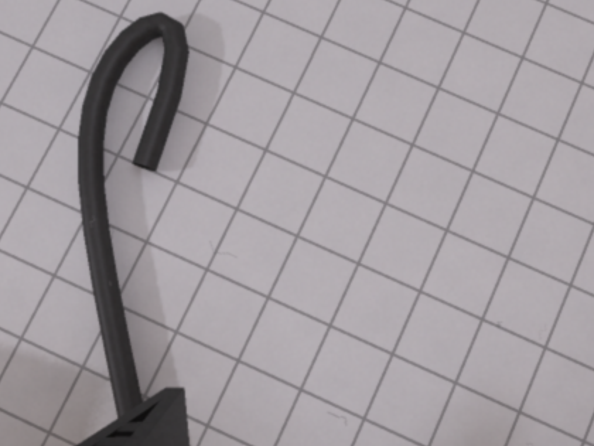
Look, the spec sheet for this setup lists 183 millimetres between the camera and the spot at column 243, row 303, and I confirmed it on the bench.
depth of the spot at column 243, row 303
183 millimetres
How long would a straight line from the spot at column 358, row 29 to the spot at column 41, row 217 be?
Roughly 106 millimetres
